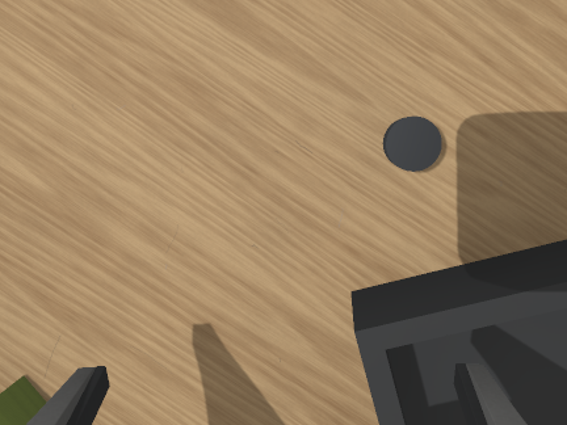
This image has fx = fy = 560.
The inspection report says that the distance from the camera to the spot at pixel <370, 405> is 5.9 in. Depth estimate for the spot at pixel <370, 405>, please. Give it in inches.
5.9 in
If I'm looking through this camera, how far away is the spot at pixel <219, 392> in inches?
6 in
